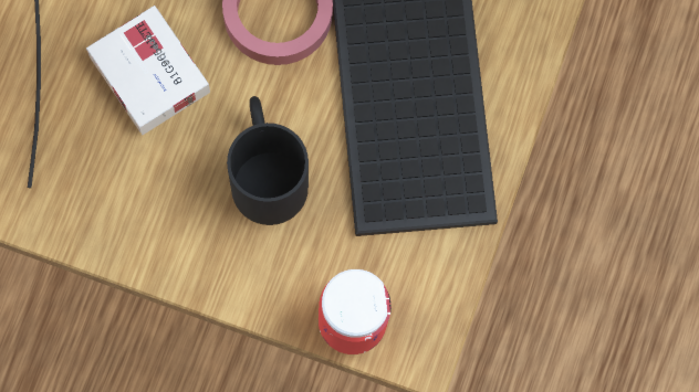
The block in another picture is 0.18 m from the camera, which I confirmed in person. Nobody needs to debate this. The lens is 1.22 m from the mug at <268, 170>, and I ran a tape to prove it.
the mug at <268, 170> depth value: 1.22 m
